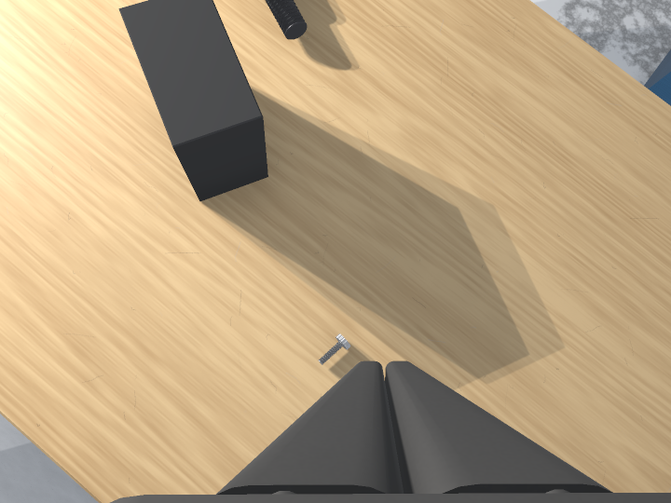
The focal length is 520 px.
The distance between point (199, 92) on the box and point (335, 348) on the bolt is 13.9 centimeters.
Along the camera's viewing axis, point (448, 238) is 29.2 centimeters out.
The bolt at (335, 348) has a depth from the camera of 26.6 centimeters.
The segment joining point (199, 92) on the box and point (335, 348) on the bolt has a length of 13.9 centimeters.
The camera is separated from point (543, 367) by 28 centimeters.
